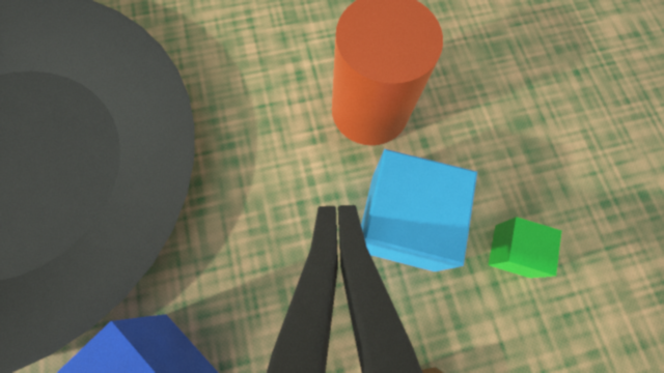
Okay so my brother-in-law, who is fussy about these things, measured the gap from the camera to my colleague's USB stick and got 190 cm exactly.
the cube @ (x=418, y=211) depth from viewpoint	15 cm
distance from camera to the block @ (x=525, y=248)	17 cm
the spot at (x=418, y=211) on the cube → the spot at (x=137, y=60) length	17 cm
